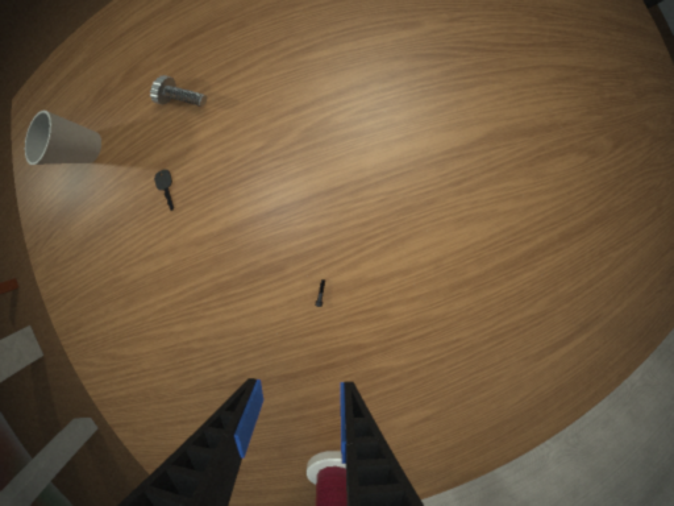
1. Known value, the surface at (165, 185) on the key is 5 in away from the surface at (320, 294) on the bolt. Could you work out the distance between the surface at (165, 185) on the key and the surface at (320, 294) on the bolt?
5 in
